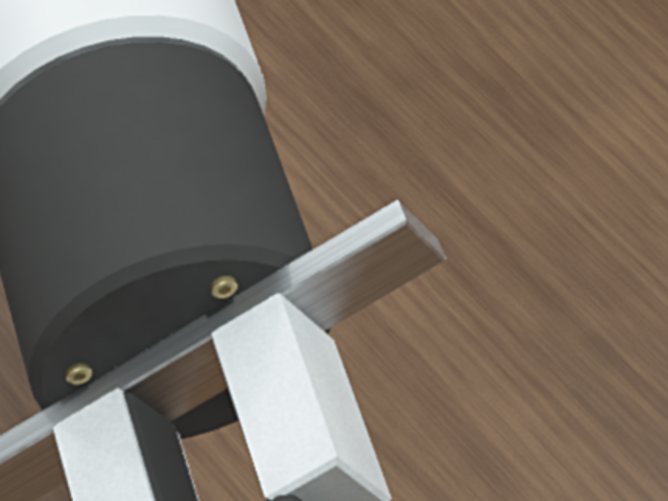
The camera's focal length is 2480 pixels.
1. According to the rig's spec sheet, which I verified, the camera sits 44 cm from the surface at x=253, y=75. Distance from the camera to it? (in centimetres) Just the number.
44
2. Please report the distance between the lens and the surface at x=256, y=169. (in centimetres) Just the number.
41.3
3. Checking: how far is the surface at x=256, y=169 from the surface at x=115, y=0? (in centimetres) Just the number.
3.9
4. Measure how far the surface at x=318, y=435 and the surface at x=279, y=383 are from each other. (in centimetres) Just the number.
1.2
